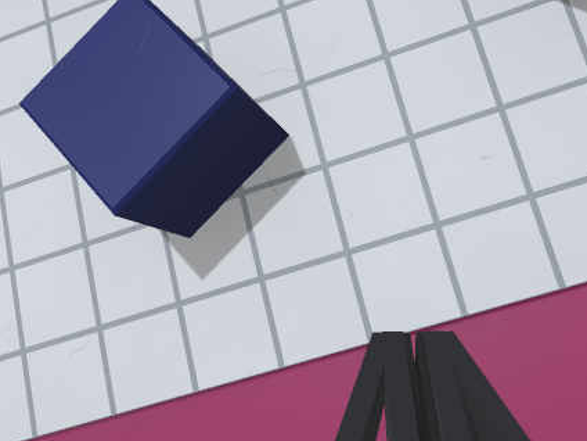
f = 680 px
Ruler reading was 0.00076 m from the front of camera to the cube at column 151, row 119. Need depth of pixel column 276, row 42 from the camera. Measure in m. It's about 0.157 m away.
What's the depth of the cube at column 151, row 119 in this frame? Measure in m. 0.00076 m can't be right. It looks like about 0.125 m.
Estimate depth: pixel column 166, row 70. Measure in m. 0.126 m.
